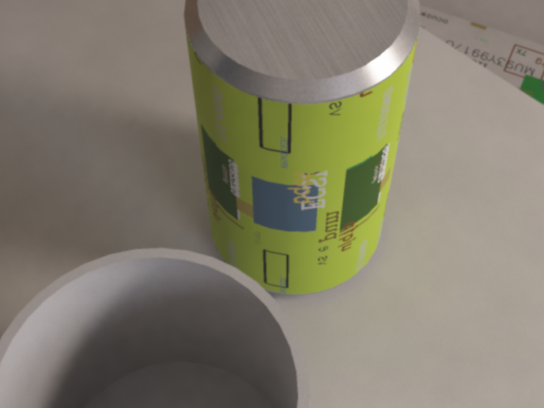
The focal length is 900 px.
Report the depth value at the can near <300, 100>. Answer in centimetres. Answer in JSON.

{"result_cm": 23.3}

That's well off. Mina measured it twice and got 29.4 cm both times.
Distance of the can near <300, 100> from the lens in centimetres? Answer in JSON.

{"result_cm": 29.4}

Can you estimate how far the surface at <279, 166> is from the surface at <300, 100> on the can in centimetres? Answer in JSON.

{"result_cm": 4}

